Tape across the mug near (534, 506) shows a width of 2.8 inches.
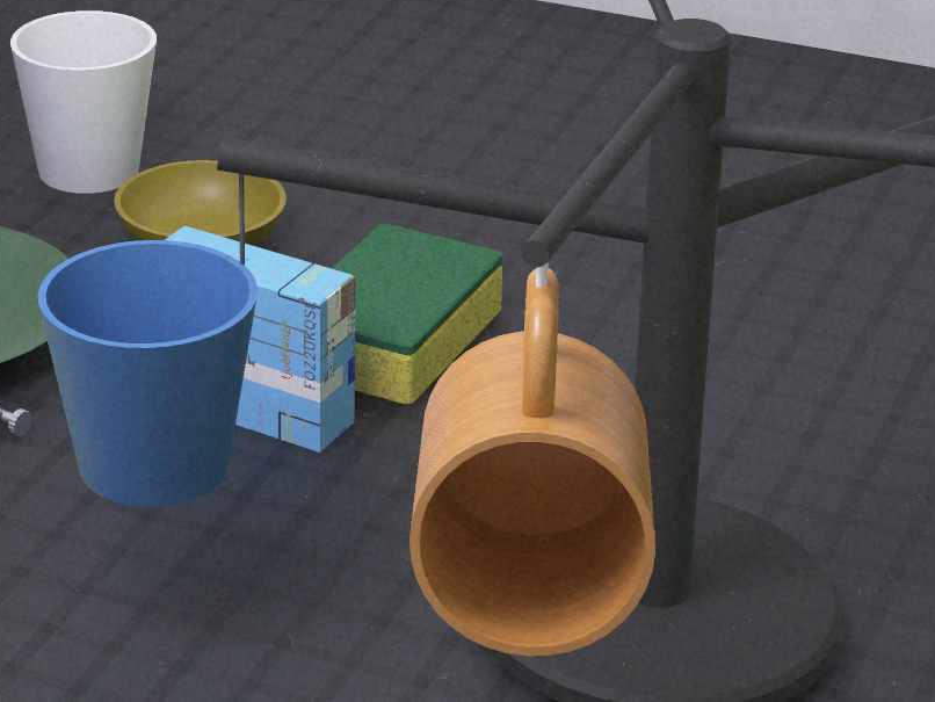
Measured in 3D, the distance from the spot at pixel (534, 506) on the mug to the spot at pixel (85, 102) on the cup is 20.9 inches.
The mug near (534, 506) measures 2.8 inches across.
